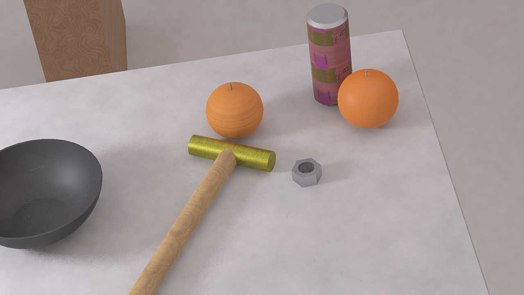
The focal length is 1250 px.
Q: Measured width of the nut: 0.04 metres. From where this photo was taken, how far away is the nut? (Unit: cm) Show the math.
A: Actual size ≈ 4.0 cm (as stated)
Opposite edges: (292, 175), (321, 170)
Apparent size = sqrt((321 - 292)^2 + (175 - 170)^2) = 29 px
Depth = focal length * actual size / apparent size = 1250 * 4.0 / 29 = 172.4 cm
